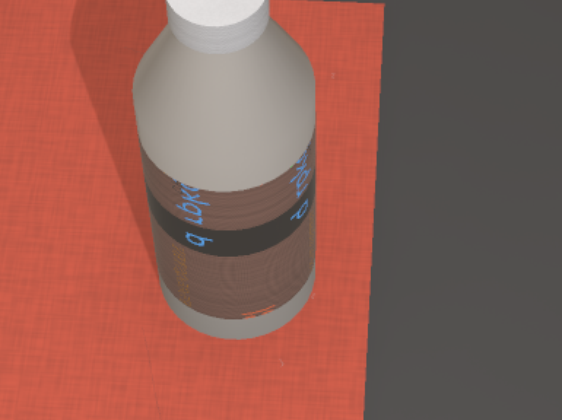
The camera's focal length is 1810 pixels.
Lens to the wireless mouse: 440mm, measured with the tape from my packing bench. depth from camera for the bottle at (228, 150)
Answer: 543mm
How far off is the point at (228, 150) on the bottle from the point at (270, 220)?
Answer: 45mm
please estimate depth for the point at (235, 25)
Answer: 512mm
